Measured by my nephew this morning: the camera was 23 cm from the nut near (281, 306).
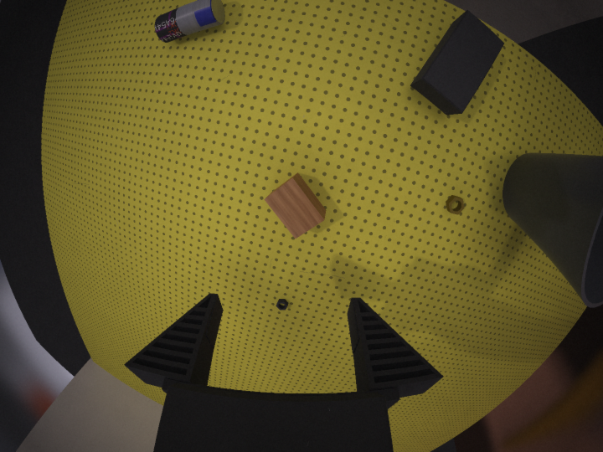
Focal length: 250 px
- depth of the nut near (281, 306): 23 cm
